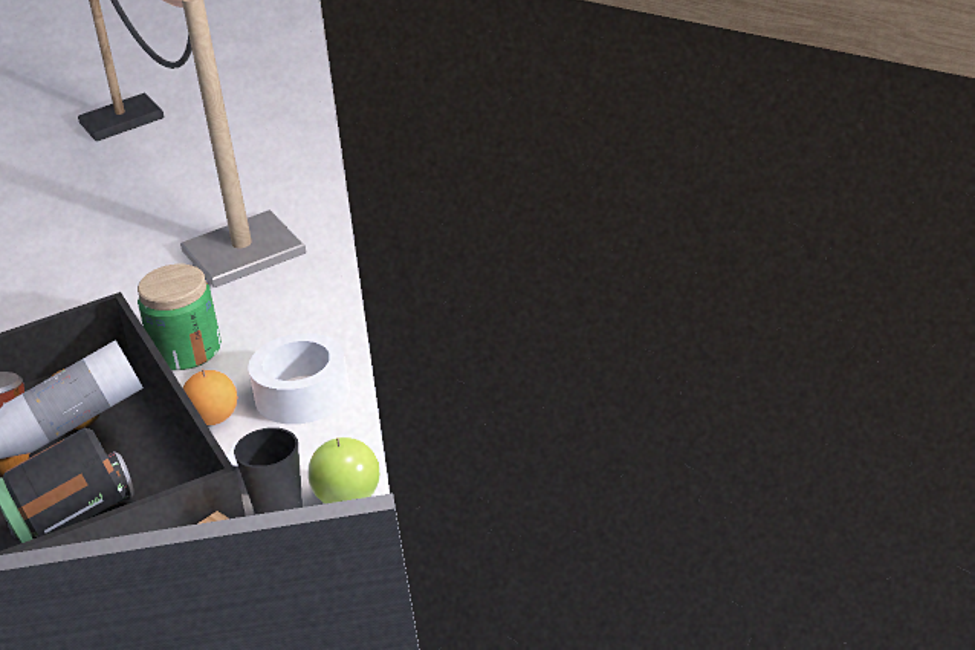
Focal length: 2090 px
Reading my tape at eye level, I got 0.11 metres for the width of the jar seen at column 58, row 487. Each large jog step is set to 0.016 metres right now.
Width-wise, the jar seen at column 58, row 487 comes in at 0.11 metres.
